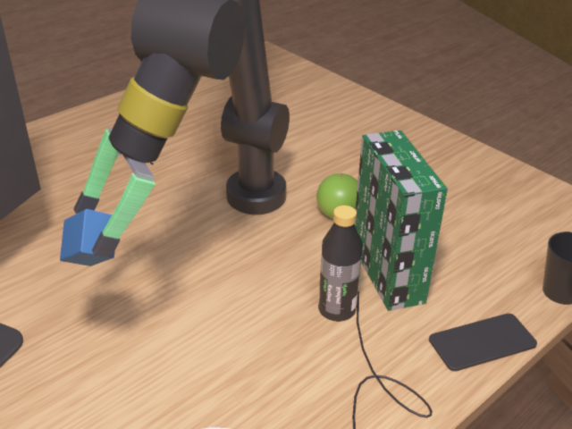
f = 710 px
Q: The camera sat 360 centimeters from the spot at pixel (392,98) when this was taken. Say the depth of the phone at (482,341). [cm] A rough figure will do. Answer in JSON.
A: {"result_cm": 100}
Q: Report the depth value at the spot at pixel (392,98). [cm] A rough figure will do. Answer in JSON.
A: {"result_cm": 360}
